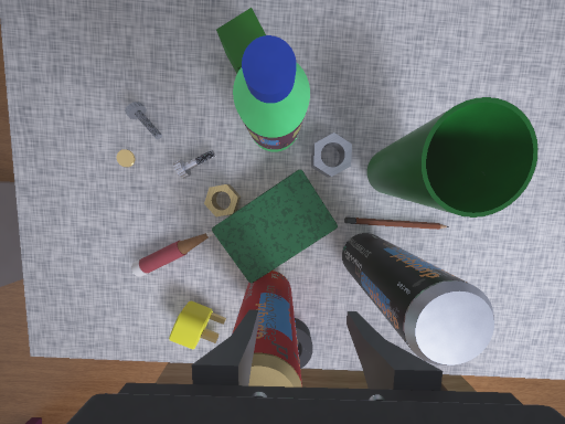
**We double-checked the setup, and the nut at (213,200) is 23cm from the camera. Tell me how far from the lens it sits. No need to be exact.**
It's 23cm.

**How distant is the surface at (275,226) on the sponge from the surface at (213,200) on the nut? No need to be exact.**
It comes to 7cm.

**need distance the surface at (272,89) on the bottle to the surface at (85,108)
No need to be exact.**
24cm

